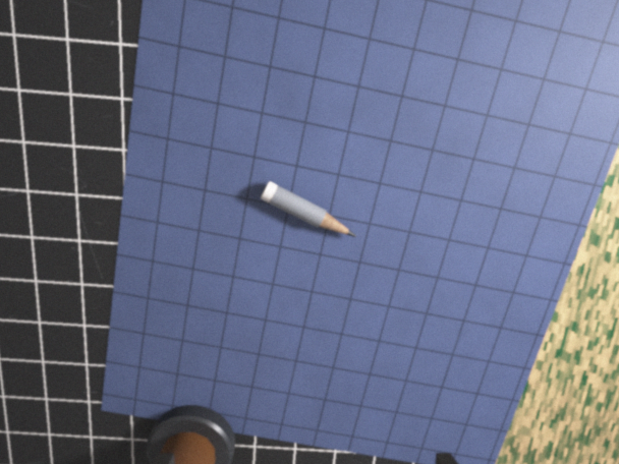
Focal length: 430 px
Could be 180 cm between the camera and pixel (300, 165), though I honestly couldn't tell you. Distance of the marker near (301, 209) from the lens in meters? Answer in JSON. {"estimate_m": 0.38}
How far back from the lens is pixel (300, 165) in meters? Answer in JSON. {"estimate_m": 0.388}
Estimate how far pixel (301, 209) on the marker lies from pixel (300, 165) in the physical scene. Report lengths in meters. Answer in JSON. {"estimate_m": 0.041}
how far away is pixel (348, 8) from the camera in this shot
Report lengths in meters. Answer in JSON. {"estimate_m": 0.356}
